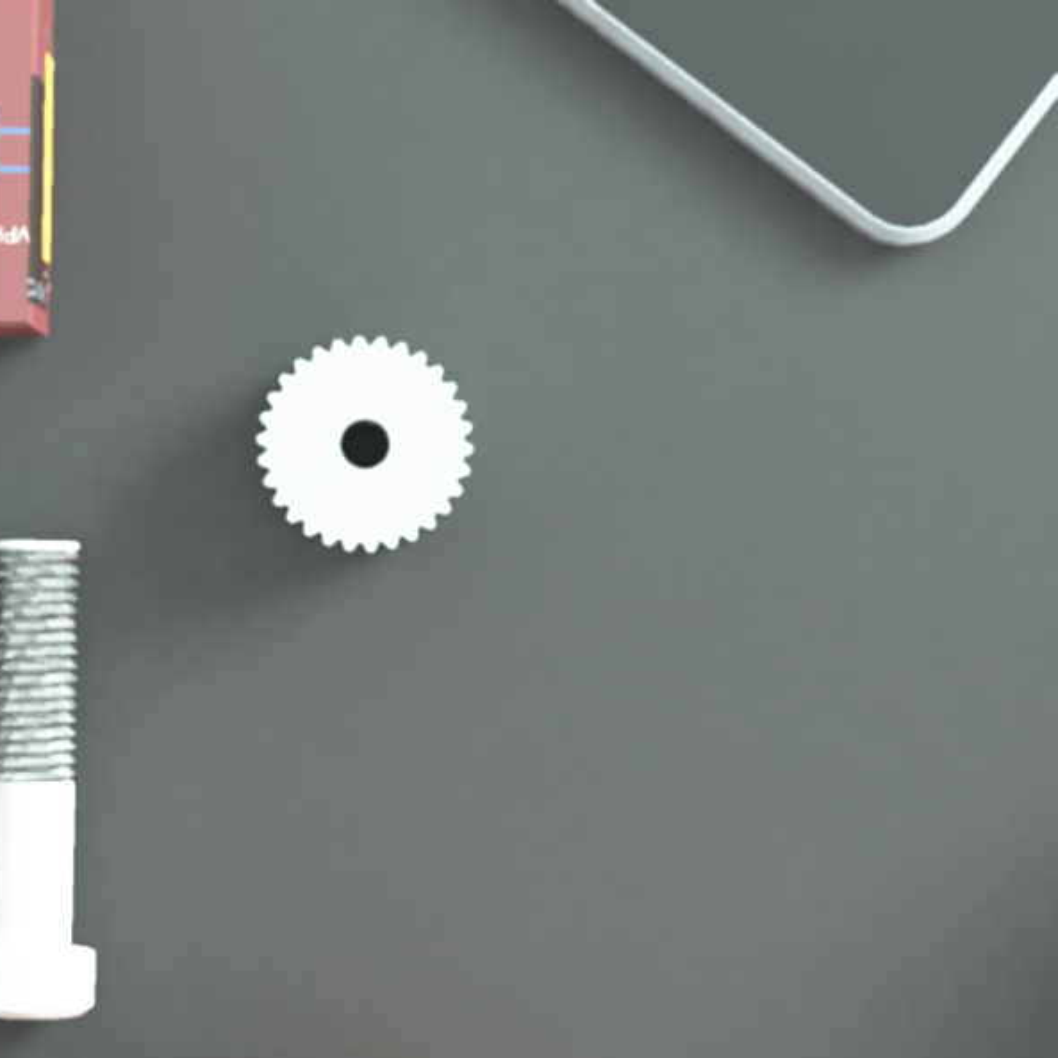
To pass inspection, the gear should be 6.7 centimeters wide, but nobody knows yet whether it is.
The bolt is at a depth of 55.2 centimeters.
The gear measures 2.8 centimeters across.
